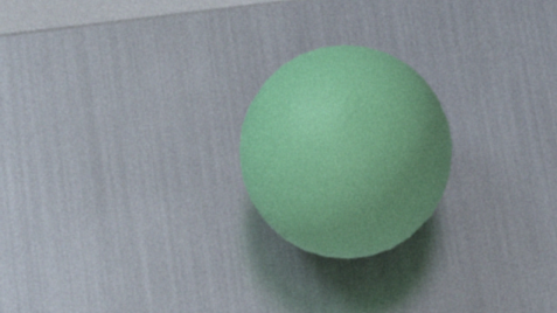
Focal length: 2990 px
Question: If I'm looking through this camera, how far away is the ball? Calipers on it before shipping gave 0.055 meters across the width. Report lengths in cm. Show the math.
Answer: True size ≈ 5.5 cm, as given
Opposite edges: (271, 77), (420, 225)
Size in the image = √((420 - 271)² + (225 - 77)²) = 210 px
Depth = focal length × true size / size in the image = 2990 × 5.5 / 210 = 78.3 cm
